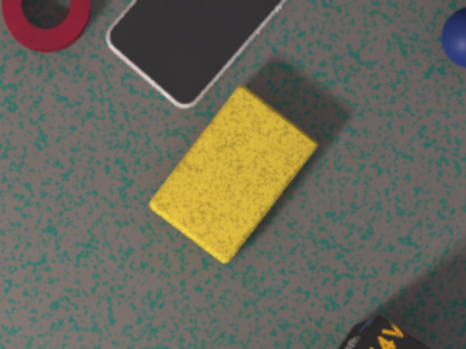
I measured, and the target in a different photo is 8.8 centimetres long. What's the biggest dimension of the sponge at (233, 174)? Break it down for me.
Depth ~ 167.6 cm
Opposite edges: (186, 235), (280, 113)
Size in pixels = sqrt((280 - 186)**2 + (235 - 113)**2) = 154 px
Focal length ~ 2600 px
True size = depth * size in pixels / focal length = 167.6 * 154 / 2600 = 9.9 cm
